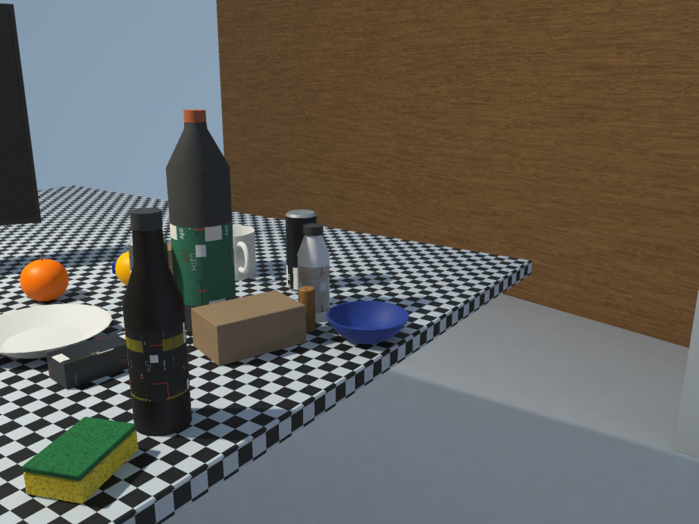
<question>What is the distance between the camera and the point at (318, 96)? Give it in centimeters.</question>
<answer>493.1</answer>
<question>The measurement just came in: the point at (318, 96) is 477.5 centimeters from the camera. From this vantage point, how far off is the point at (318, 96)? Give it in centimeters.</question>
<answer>477.5</answer>
